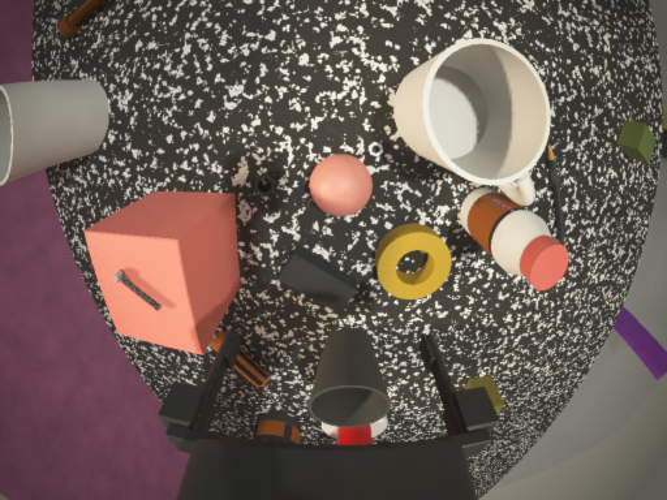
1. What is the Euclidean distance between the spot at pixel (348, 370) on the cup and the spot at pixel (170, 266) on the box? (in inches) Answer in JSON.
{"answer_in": 6.1}
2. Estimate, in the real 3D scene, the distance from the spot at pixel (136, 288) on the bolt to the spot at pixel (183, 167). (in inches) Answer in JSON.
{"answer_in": 4.4}
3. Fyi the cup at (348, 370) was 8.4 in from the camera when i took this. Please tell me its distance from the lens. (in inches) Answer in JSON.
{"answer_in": 8.4}
